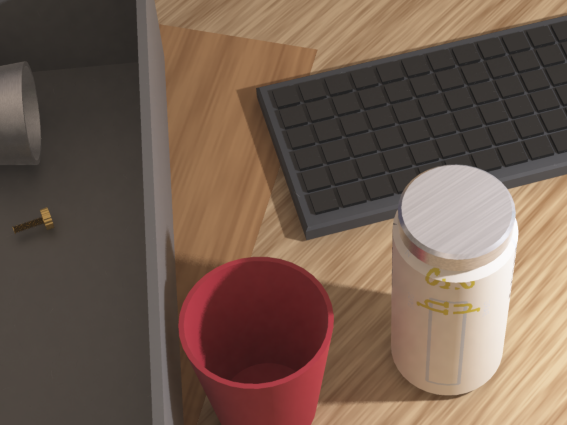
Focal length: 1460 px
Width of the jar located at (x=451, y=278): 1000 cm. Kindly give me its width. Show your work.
1000 cm can't be right, so I'll go by the picture.
Depth ≈ 82.5 cm
Opposite edges: (392, 277), (511, 282)
Size in the image = sqrt((511 - 392)^2 + (282 - 277)^2) = 119 px
Real size = depth * size in the image / focal length = 82.5 * 119 / 1460 = 6.7 cm
